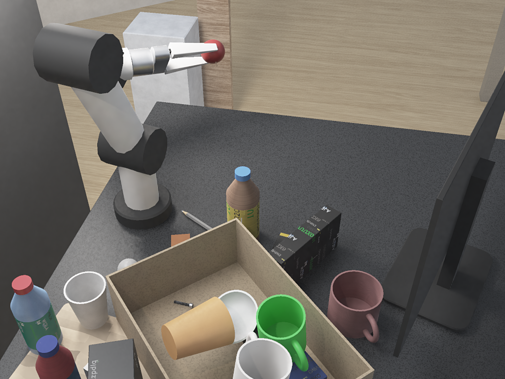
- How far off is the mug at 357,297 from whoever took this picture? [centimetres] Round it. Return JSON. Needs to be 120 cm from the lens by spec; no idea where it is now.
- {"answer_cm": 108}
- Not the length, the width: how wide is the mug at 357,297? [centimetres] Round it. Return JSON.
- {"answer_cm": 9}
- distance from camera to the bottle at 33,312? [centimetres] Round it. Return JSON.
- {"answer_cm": 92}
